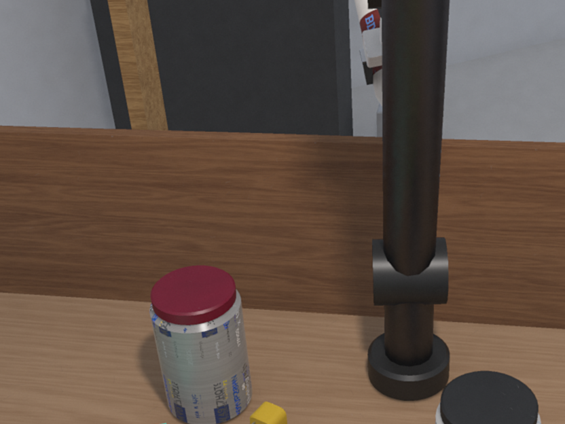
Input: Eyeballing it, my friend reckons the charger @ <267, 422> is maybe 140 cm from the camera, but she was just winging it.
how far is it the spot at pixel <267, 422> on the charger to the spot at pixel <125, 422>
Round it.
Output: 16 cm
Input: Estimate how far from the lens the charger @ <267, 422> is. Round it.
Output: 84 cm
